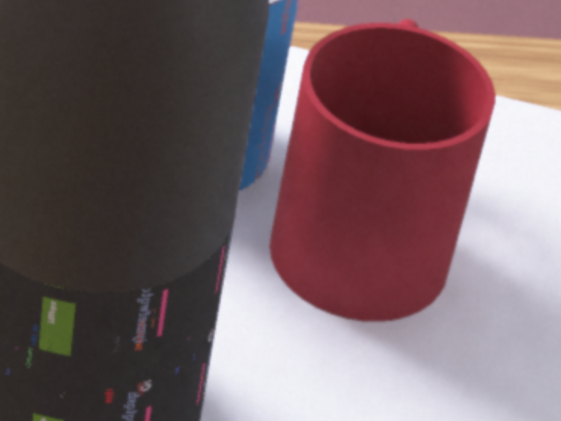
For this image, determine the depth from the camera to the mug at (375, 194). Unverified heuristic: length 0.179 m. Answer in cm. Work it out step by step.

Physical span ≈ 11.9 cm
Edge pixels: (335, 314), (416, 24)
Apparent span = √((416 − 335)² + (314 − 24)²) = 301 px
Focal length ≈ 1980 px
Distance from the camera = focal length × physical span ÷ apparent span = 1980 × 11.9 ÷ 301 = 78.3 cm
